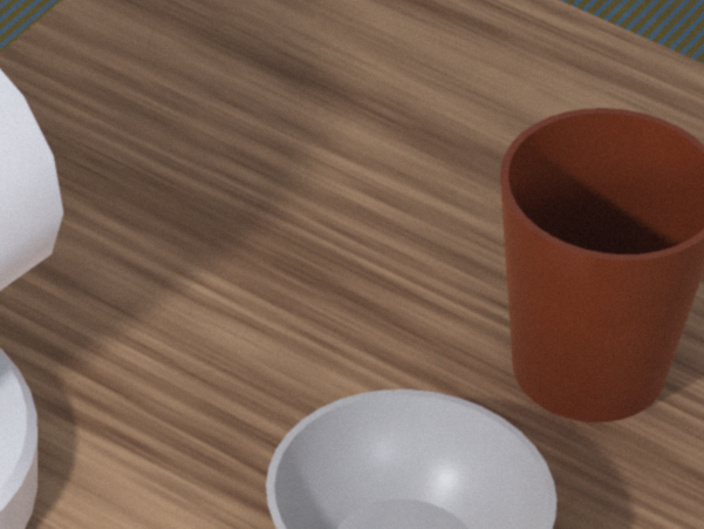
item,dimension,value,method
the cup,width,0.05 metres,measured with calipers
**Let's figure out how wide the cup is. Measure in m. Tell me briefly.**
The physical width of the cup comes out to 0.05 metres.

